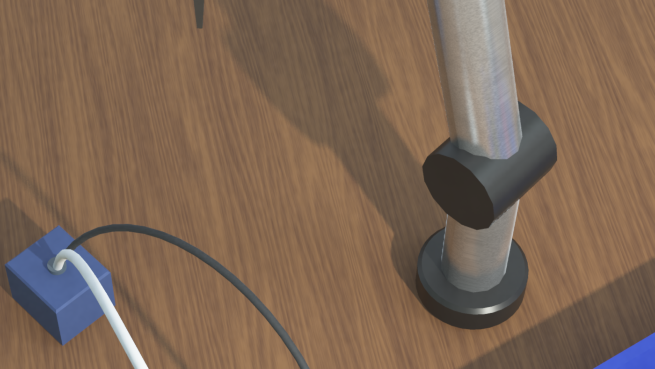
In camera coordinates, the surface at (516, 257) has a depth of 1.59m.
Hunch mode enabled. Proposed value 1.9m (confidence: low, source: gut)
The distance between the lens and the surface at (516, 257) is 1.59m.
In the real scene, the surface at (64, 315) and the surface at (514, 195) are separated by 0.43m, point to point.
